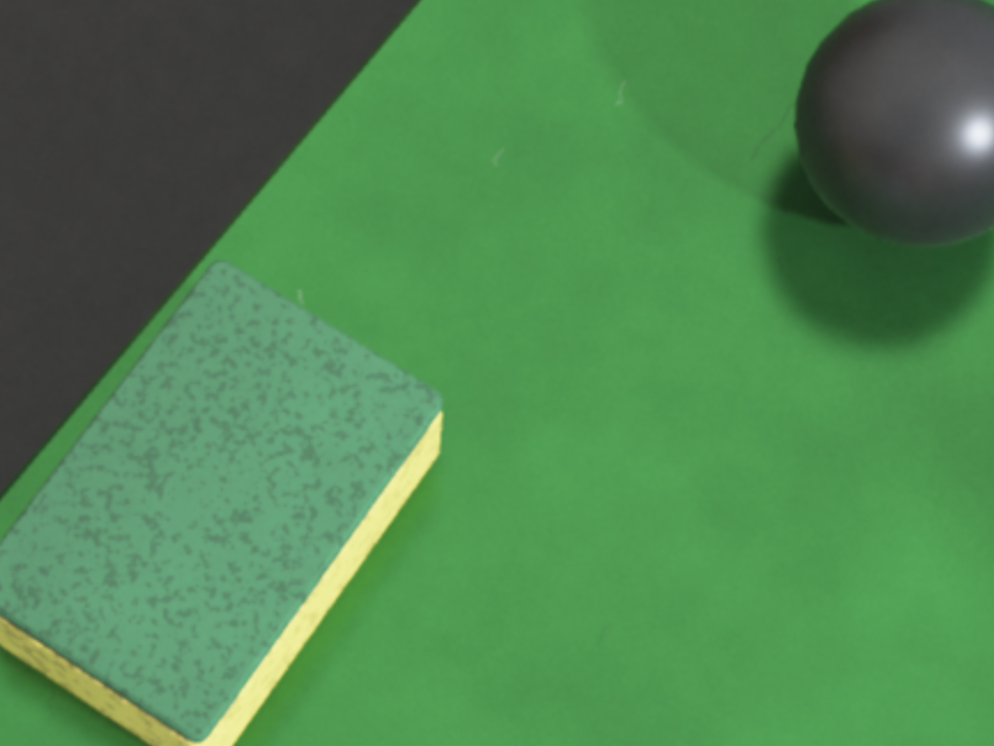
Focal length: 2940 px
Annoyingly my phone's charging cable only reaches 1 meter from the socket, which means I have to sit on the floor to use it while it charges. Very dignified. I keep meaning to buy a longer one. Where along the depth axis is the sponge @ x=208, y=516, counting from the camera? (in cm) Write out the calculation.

Actual size: about 11.1 cm
Endpoints: (78, 694), (336, 330)
Size in the image = sqrt((336 - 78)^2 + (694 - 330)^2) = 446 px
Depth = focal length * actual size / size in the image = 2940 * 11.1 / 446 = 73.2 cm
